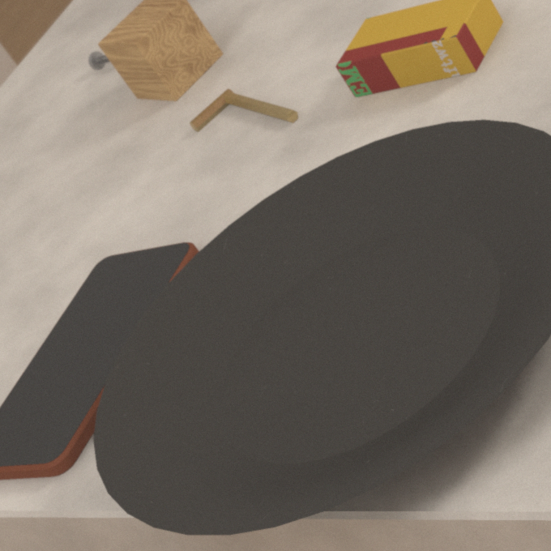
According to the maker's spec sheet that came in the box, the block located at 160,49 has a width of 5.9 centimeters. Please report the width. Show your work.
Physical span ≈ 5.9 cm (as stated)
No estimate is needed, so the answer is 5.9 cm.
